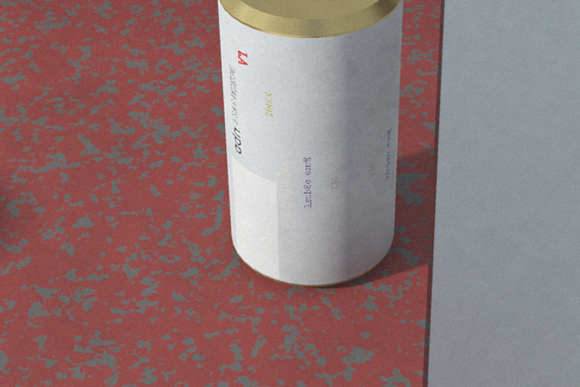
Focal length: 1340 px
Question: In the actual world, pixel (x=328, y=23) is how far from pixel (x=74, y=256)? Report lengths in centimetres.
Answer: 16 centimetres.

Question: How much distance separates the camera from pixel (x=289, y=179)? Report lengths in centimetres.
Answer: 49.1 centimetres.

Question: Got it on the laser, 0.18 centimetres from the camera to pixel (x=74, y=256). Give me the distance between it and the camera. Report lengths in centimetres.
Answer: I think there's been a mix-up: it looks like 54.5 centimetres, not 0.18 centimetres.

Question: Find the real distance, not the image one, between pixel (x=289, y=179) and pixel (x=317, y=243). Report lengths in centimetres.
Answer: 3.1 centimetres.

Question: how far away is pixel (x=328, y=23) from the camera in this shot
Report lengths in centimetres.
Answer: 45.2 centimetres.

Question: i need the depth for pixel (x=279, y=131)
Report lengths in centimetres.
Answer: 47.9 centimetres.

